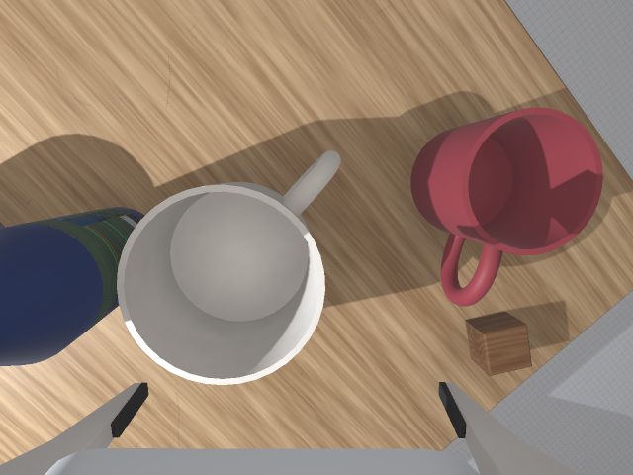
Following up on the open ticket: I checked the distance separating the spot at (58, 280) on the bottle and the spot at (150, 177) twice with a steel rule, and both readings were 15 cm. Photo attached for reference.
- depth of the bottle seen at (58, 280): 19 cm
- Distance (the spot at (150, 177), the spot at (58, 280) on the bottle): 15 cm
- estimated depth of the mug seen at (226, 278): 33 cm
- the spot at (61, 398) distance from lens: 34 cm
